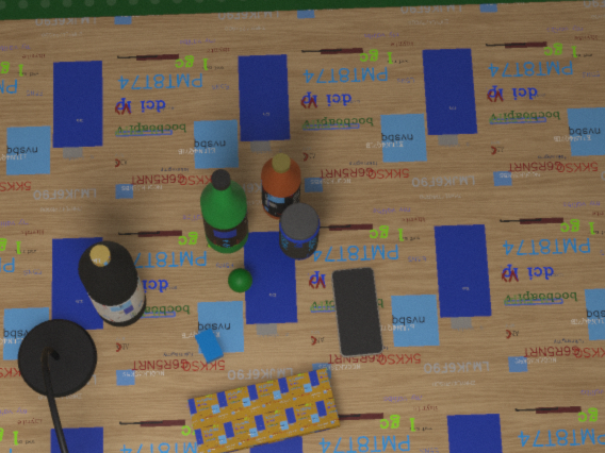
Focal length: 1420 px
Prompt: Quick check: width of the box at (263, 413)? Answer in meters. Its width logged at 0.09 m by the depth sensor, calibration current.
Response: 0.09 m

